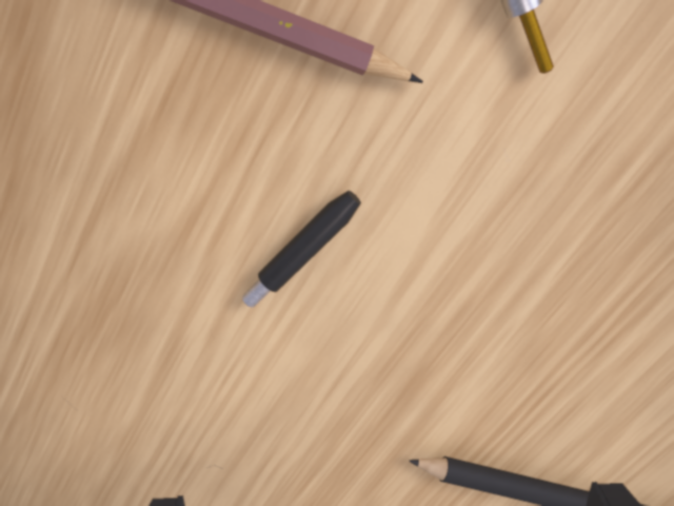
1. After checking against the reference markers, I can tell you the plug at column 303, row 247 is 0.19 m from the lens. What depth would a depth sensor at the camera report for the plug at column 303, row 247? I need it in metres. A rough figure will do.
0.19 m
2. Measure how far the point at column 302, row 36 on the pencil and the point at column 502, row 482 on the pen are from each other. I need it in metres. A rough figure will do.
0.19 m
